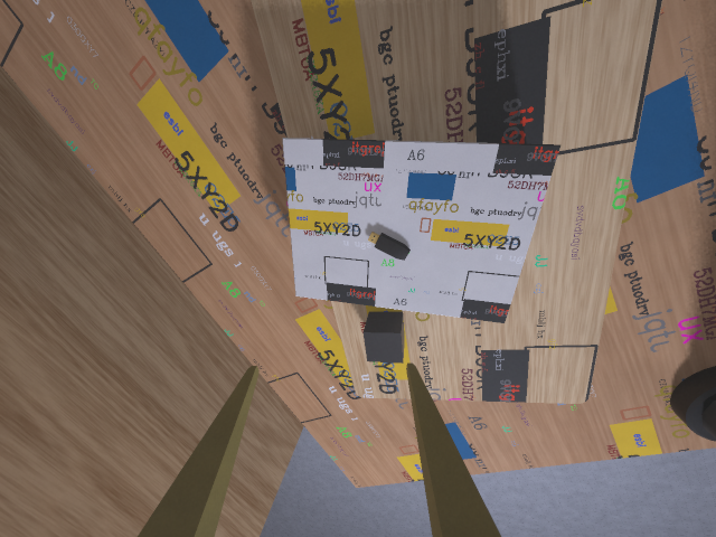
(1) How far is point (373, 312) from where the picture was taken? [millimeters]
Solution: approx. 311 millimeters
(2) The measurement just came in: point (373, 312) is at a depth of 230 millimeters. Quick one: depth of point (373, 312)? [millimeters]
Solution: 230 millimeters
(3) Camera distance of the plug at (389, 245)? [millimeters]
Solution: approx. 154 millimeters
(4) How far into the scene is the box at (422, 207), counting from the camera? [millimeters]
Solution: approx. 145 millimeters
